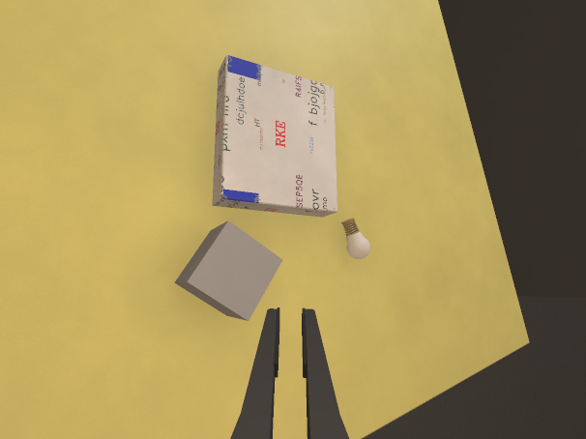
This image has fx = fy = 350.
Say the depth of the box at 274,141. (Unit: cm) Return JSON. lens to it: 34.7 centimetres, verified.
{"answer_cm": 34.7}
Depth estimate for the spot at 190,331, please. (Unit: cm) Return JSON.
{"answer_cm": 31.1}
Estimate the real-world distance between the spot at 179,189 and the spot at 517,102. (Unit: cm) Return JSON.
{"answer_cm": 81.3}
